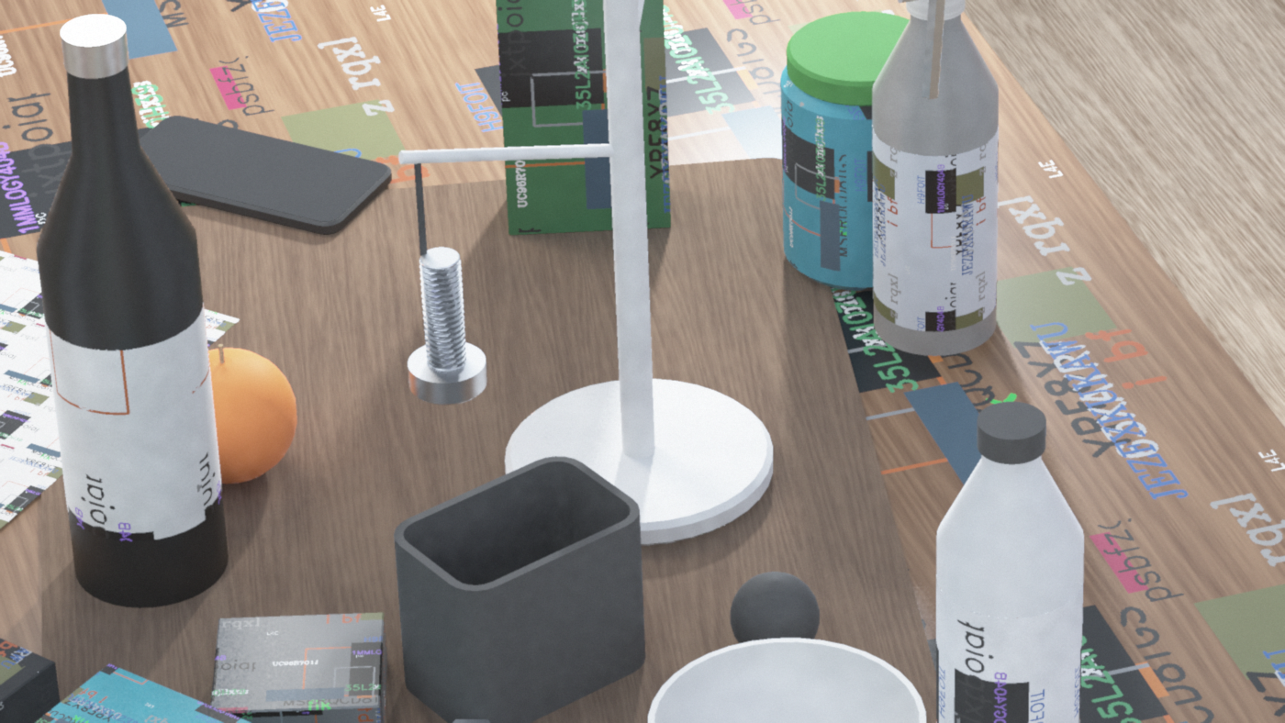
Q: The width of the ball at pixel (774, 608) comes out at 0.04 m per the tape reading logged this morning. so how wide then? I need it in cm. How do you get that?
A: Physical size = 4.0 cm (given)
Answer: 4.0 cm
